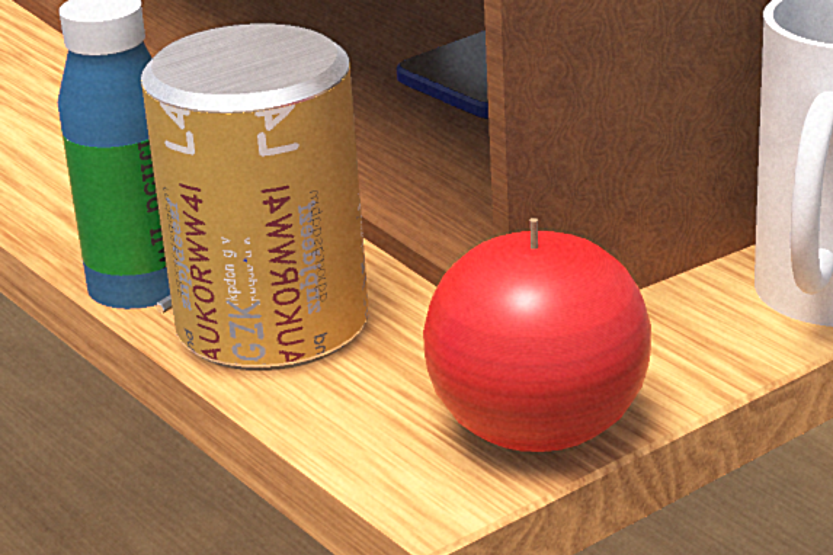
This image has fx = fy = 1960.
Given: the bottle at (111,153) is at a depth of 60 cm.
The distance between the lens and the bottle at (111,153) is 60 cm.
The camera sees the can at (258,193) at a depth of 56 cm.
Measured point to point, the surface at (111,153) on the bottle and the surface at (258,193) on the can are 7 cm apart.
